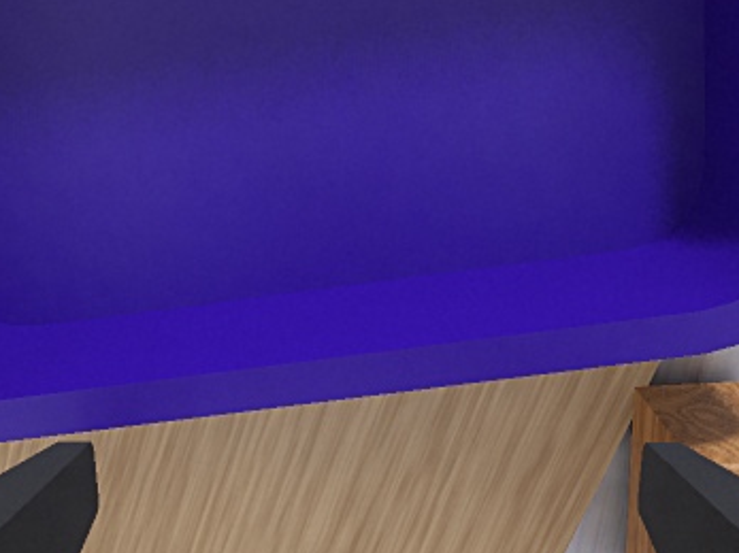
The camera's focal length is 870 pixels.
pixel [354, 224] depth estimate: 6in.
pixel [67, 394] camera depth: 5in.
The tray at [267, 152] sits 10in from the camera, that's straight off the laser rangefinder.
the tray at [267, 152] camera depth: 10in.
